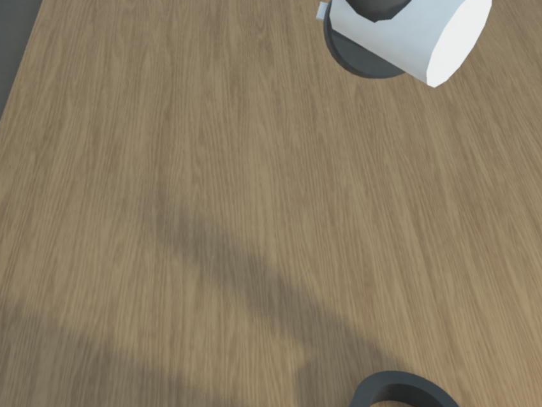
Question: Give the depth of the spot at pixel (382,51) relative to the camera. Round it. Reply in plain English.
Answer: I'd say 58 cm.

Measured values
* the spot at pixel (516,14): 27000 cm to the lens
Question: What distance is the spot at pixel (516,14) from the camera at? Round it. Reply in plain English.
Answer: I think there's been a mix-up: it looks like 168 cm, not 27000 cm.

